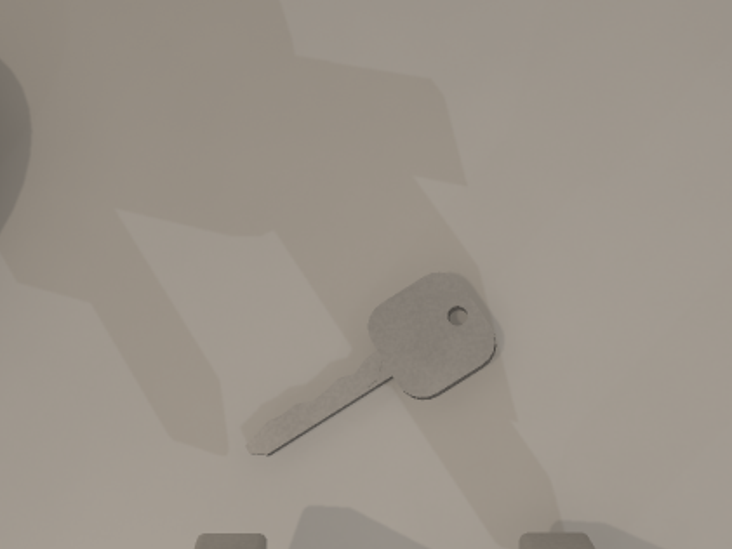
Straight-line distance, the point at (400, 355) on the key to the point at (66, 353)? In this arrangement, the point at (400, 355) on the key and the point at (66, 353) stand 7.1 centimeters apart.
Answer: 7.1 centimeters.
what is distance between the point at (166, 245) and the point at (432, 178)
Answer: Approximately 5.8 centimeters.
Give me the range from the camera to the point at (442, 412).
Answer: Approximately 14.6 centimeters.
